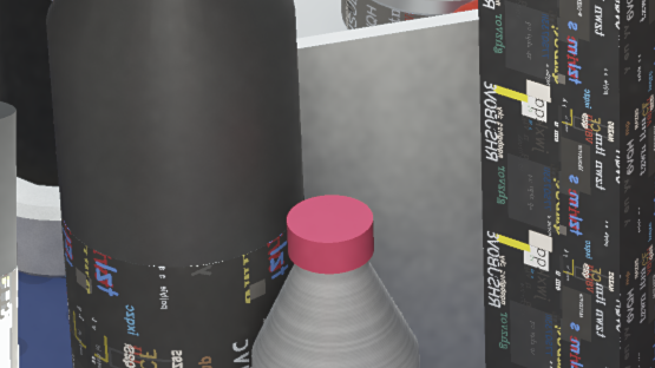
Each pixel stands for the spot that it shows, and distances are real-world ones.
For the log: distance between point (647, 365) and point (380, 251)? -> About 0.2 meters apart.
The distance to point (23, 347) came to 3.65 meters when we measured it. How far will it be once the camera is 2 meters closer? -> It works out to 1.65 meters.
